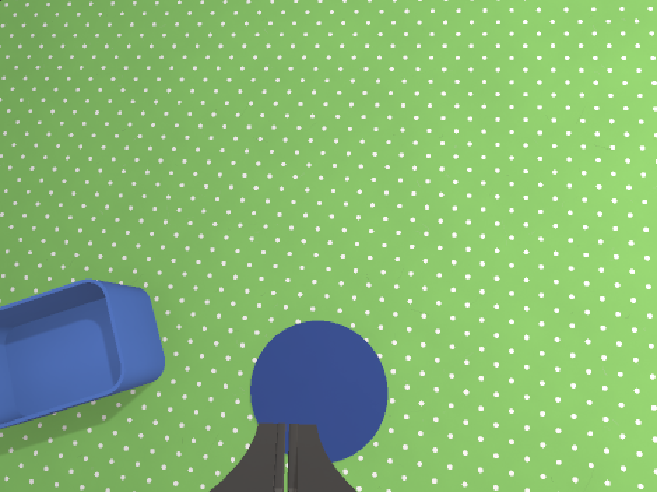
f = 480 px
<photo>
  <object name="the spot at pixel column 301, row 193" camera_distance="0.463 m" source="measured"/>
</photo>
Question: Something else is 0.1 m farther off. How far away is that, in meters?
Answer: 0.563 m

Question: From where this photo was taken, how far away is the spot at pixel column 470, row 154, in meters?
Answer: About 0.46 m

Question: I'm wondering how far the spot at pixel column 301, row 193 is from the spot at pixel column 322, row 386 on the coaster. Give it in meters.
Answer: About 0.18 m

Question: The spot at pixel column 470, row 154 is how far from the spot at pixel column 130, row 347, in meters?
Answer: About 0.347 m

